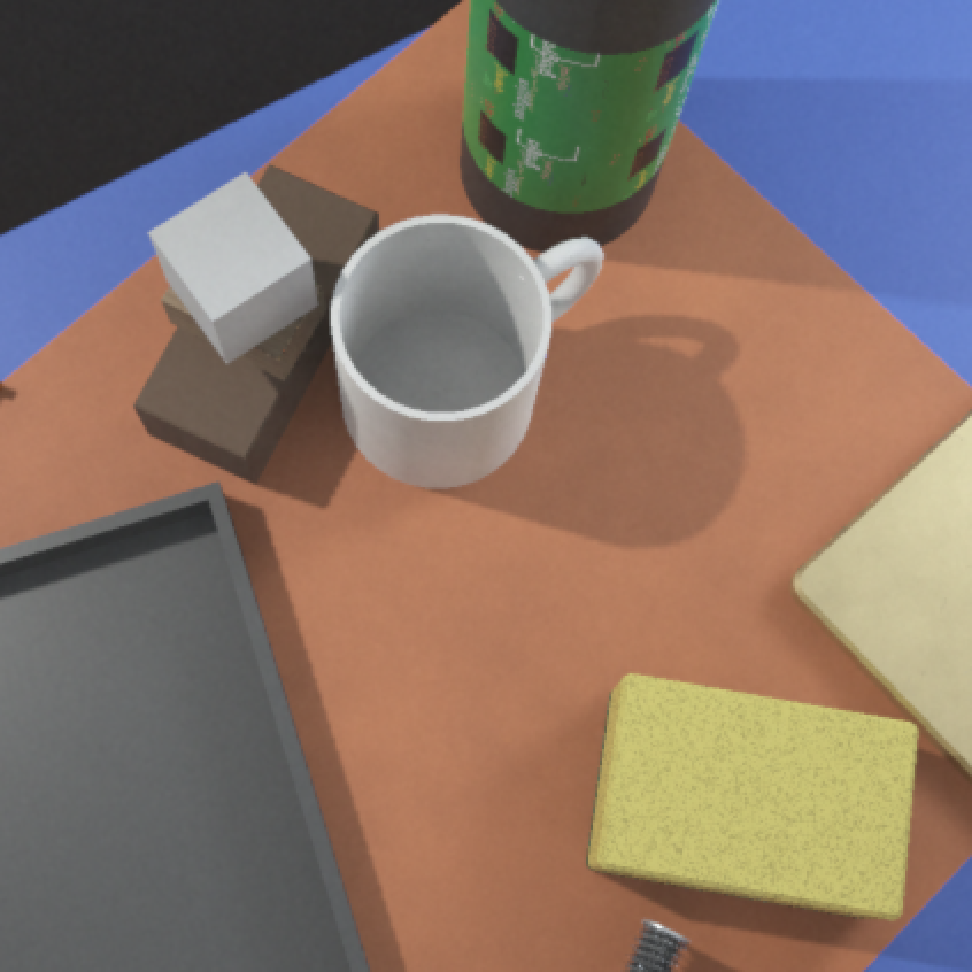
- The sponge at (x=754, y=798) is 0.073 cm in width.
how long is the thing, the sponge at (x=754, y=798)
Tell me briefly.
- around 0.115 m
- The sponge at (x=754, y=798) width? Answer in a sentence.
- About 0.073 m, going by the photo. Is 0.073 cm a typo?
